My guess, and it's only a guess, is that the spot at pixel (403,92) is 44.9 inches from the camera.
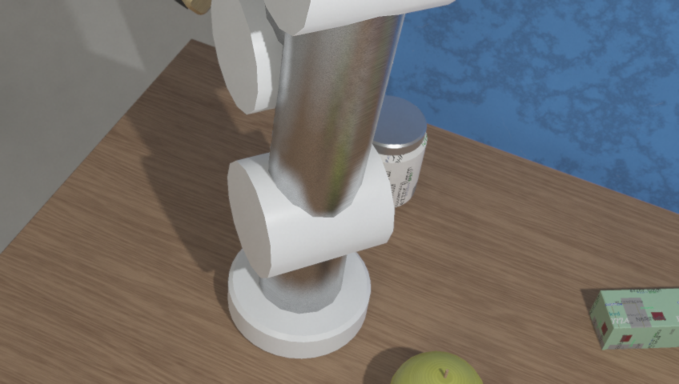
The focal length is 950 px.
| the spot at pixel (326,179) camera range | 28.3 inches |
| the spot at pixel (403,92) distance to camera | 49.4 inches |
